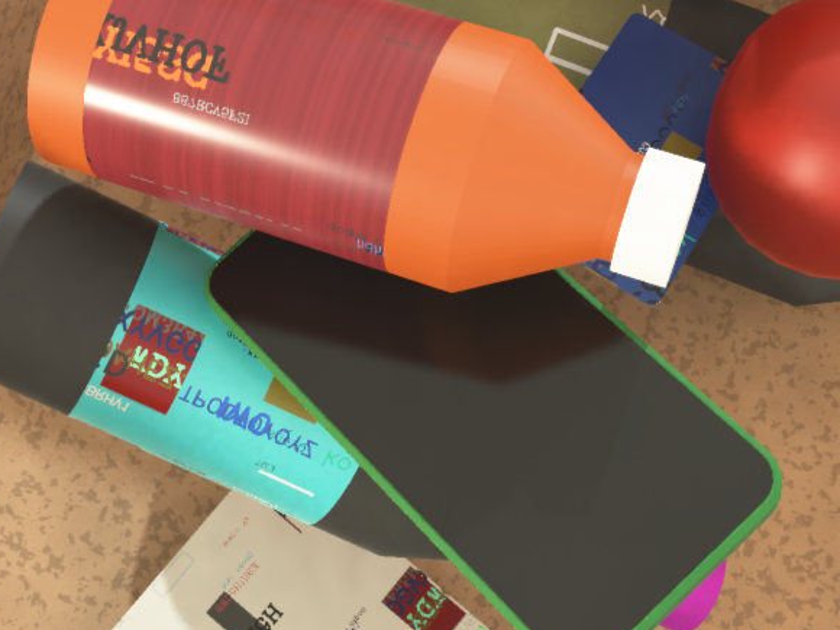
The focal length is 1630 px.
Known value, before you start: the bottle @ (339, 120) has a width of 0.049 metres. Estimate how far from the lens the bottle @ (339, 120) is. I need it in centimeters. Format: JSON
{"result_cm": 29.7}

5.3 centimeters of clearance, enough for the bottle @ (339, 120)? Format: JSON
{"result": true}

